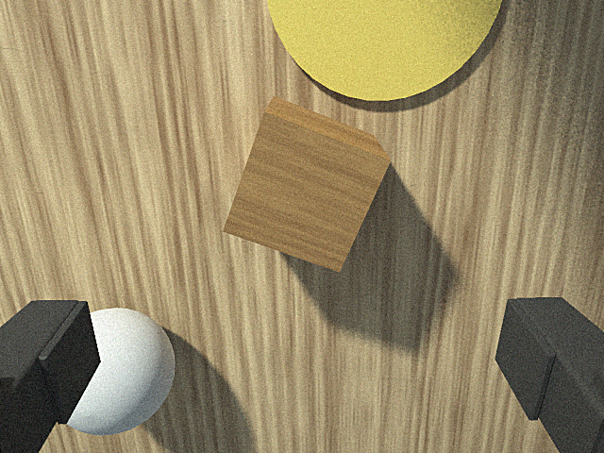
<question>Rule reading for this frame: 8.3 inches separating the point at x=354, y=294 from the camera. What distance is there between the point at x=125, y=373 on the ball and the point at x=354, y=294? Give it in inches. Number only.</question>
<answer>3.9</answer>
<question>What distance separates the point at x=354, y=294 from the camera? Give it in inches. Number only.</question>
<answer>8.3</answer>
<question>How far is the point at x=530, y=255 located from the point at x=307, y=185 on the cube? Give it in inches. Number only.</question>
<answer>4.4</answer>
